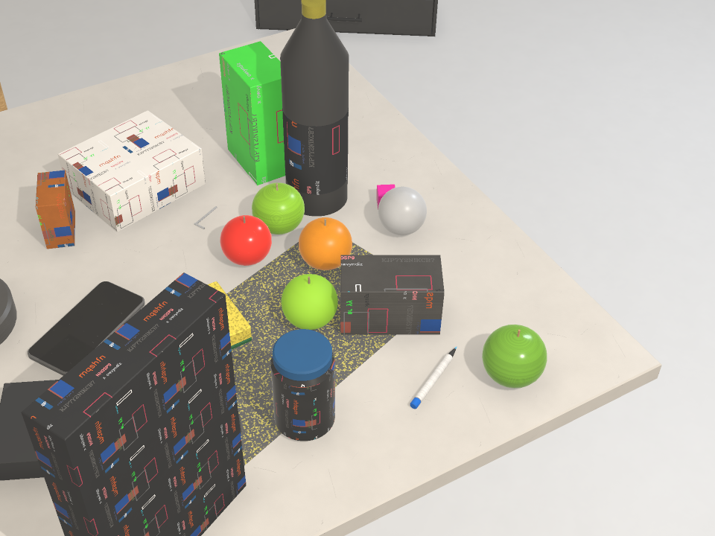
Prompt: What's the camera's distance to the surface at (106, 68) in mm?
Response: 2915 mm, roughly.

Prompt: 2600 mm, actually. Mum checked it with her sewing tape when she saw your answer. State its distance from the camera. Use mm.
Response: It's 2600 mm.

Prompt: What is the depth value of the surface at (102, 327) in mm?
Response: The depth is 1109 mm.

